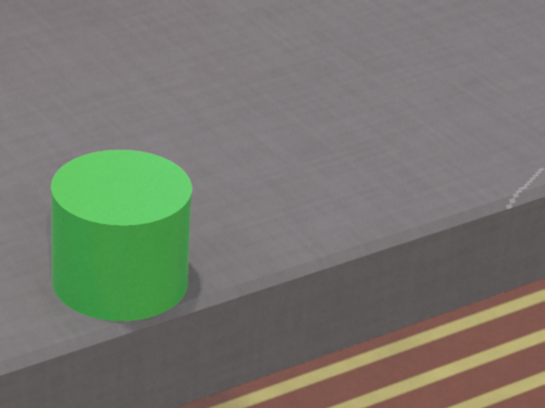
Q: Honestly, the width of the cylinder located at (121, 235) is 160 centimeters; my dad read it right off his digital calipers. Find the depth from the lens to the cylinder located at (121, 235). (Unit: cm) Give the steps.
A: 160 centimeters can't be right, so I'll go by the picture.
Actual span ≈ 3.0 cm
Edges: (52, 235), (188, 235)
Span in the image = 188 - 52 = 136 px
Focal length ≈ 1930 px
Depth = focal length · actual span / span in the image = 1930 · 3.0 / 136 = 42.6 cm
